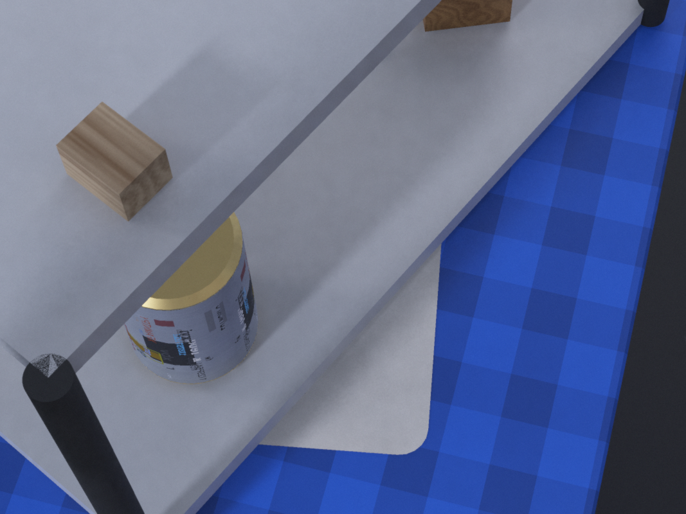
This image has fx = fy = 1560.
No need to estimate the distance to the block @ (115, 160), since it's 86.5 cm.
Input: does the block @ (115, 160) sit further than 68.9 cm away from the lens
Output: yes
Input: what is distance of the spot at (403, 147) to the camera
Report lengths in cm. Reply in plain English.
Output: The depth is 131.8 cm.
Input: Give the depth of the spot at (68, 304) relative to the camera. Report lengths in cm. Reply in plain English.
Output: The camera is 86.3 cm from the spot at (68, 304).
